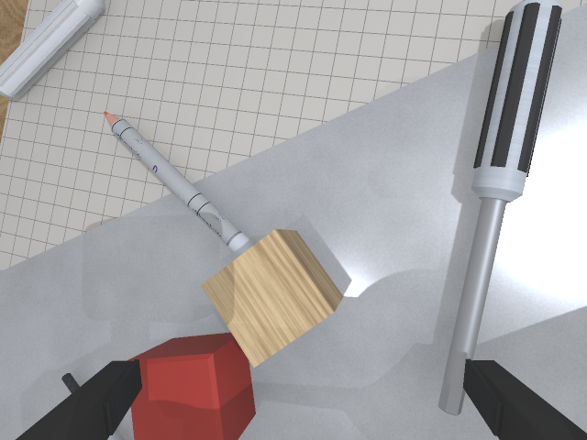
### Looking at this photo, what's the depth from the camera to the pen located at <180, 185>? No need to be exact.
Looks like 16 centimetres.

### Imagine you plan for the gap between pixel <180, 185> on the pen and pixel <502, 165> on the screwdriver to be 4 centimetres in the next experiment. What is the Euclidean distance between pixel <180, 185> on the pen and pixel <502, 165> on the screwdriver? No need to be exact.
About 12 centimetres apart.

